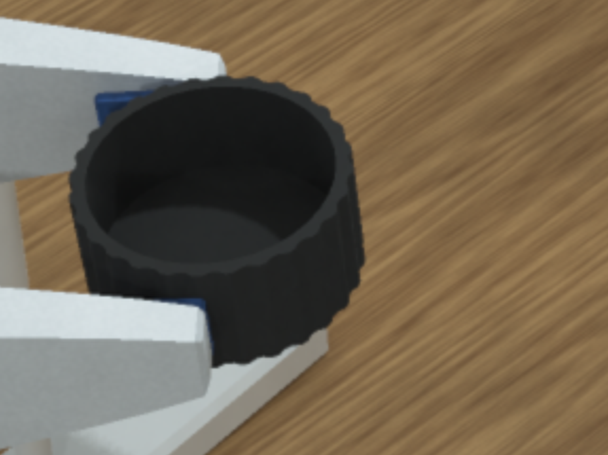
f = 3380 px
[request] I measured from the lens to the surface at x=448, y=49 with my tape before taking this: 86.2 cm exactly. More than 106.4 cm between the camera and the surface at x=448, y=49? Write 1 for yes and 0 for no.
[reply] 0
